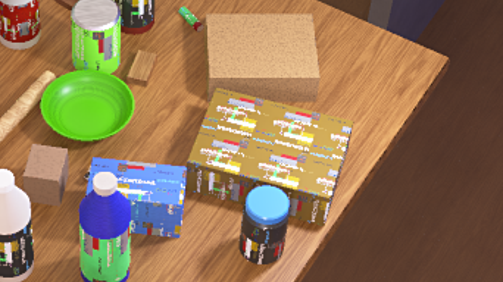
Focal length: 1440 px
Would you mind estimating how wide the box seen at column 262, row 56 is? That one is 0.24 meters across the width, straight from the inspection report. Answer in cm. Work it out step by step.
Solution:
Real size ≈ 24.0 cm (from the question)
There's nothing to calculate: the width is 24.0 cm.
